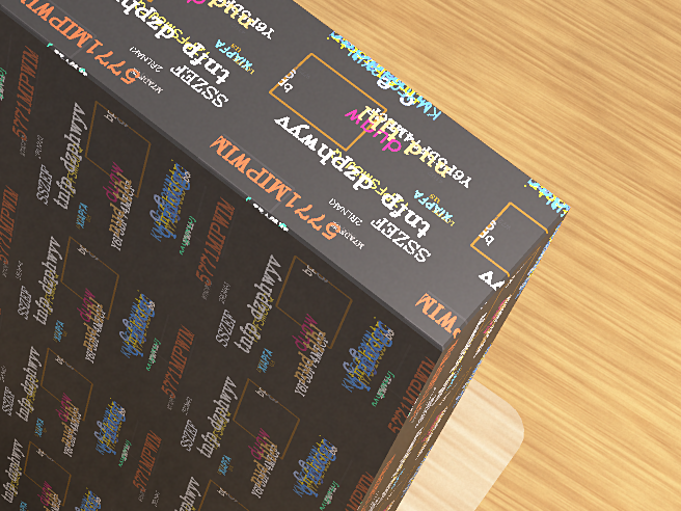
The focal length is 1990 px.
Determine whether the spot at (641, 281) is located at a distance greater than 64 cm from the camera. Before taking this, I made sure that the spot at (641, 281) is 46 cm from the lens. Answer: no
